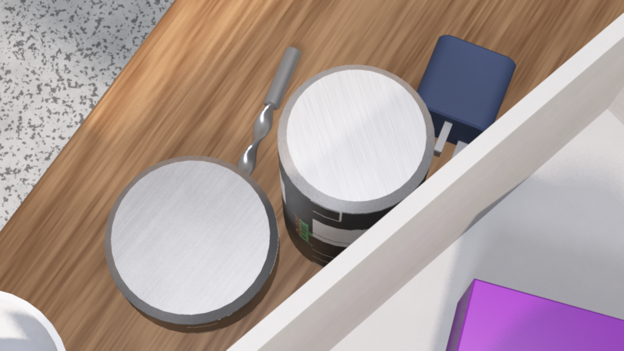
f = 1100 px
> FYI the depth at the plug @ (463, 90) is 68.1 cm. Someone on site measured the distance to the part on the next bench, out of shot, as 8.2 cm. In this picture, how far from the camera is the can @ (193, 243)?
Approximately 65.2 cm
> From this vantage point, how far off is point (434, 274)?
Approximately 68.7 cm
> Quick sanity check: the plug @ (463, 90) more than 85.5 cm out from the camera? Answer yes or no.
No
